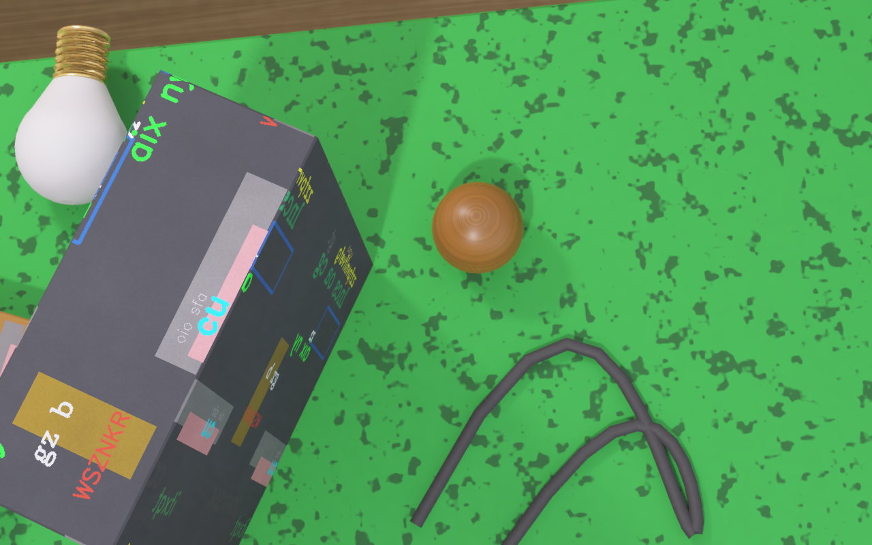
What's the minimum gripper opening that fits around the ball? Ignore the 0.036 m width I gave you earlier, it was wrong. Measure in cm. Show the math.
Distance from the camera ≈ 70.2 cm
Endpoints: (432, 227), (522, 227)
Apparent size = 522 - 432 = 90 px
Focal length ≈ 1530 px
True size = distance from the camera * apparent size / focal length = 70.2 * 90 / 1530 = 4.1 cm
